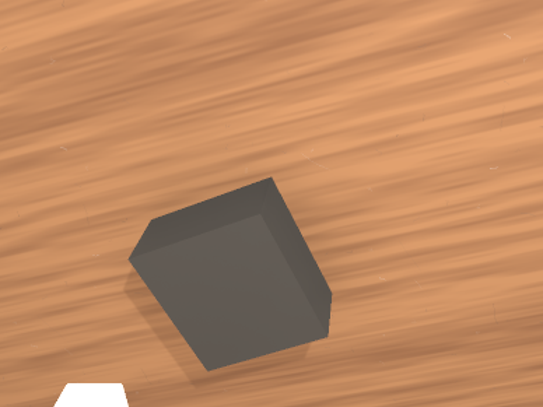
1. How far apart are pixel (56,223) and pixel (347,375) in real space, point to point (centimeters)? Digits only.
14.1
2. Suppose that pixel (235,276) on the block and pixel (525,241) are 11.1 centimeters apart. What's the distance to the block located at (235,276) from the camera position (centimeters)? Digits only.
22.5
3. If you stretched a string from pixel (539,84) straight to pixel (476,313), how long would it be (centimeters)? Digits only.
9.9
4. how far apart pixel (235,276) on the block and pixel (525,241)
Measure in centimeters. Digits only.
11.1
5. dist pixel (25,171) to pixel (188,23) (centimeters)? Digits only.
8.8
